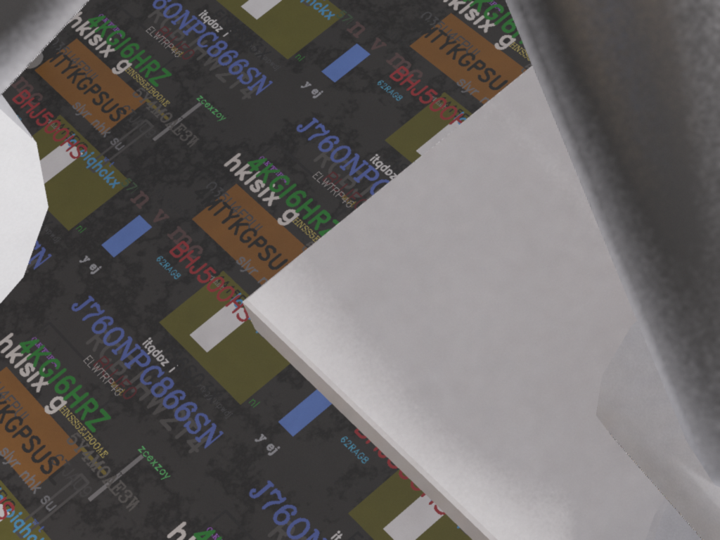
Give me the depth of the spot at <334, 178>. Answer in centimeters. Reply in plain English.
206.4 cm or so.
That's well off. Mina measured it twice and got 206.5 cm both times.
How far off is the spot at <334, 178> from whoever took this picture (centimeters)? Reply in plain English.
206.5 cm.
